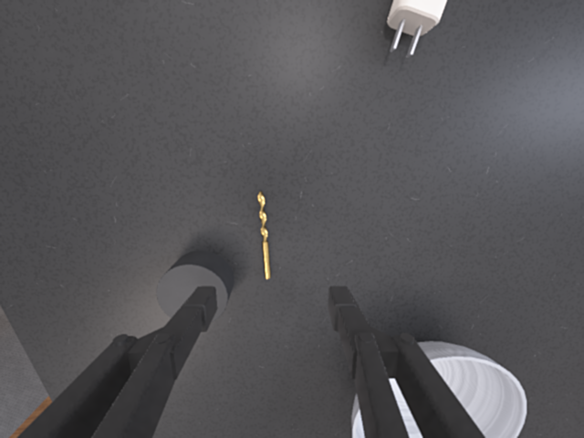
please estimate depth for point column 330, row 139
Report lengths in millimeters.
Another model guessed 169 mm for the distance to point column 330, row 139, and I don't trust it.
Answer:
198
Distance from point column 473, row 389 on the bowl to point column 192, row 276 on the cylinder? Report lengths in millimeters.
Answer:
306
